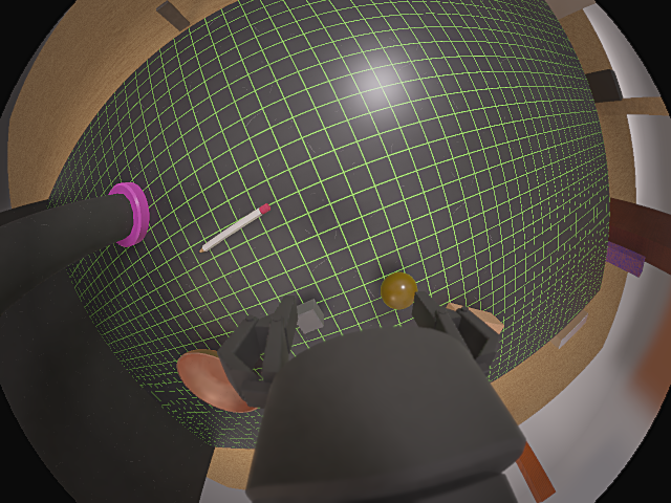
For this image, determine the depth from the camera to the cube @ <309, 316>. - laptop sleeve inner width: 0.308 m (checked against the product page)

The cube @ <309, 316> sits about 0.244 m away.

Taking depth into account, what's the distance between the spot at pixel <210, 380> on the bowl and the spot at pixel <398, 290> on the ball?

I'd say 0.349 m.

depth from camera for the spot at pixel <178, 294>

0.26 m or so.

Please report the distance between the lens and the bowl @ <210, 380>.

It's roughly 0.304 m from the lens.

